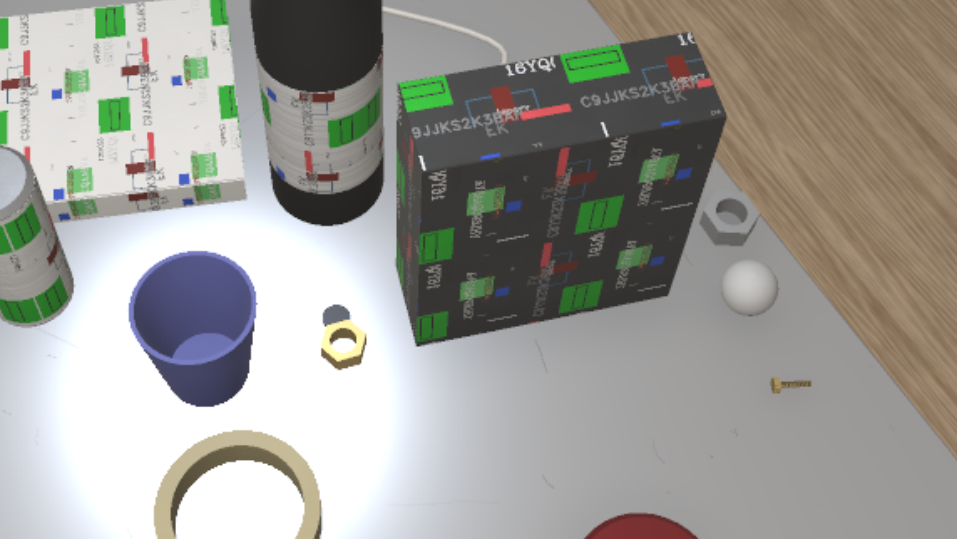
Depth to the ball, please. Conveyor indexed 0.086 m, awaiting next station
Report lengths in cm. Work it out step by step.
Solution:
Actual size ≈ 3.4 cm
Edges: (721, 287), (777, 287)
Apparent size = 777 - 721 = 56 px
Focal length ≈ 1460 px
Depth = focal length × actual size / apparent size = 1460 × 3.4 / 56 = 88.6 cm
